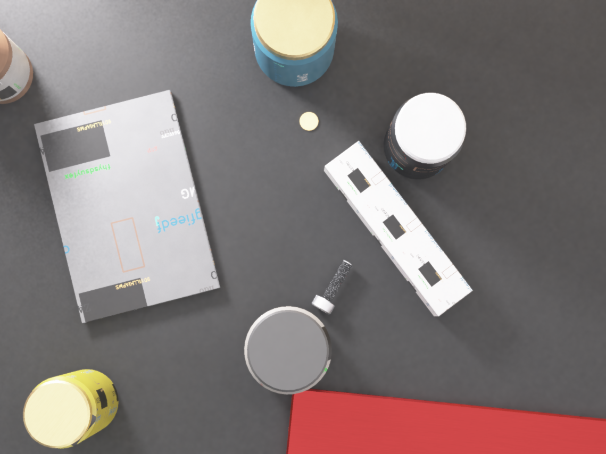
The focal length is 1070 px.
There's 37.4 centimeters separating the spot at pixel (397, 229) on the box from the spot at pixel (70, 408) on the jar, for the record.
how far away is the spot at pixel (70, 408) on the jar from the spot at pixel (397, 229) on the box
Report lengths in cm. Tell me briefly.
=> Straight line: 37.4 centimeters.
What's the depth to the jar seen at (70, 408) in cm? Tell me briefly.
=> Depth: 97.6 centimeters.
